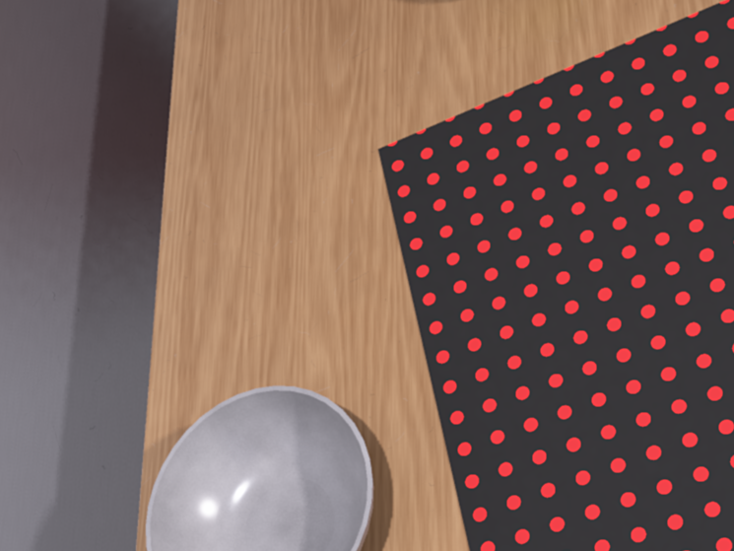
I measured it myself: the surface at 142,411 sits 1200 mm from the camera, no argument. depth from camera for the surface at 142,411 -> 1200 mm.
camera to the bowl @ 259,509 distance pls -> It's 892 mm away.
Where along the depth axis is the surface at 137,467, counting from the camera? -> 1177 mm.
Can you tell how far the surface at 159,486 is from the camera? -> Depth: 880 mm.
